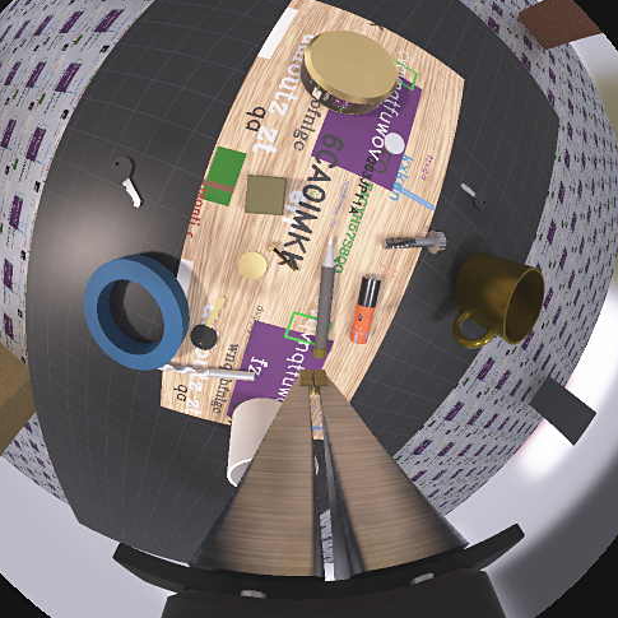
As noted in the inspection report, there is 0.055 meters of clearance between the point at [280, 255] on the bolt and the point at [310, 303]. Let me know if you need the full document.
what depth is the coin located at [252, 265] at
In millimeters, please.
213

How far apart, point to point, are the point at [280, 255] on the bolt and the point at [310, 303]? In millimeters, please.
55

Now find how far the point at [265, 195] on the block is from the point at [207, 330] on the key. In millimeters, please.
136

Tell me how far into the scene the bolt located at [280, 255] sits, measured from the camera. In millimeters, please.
211

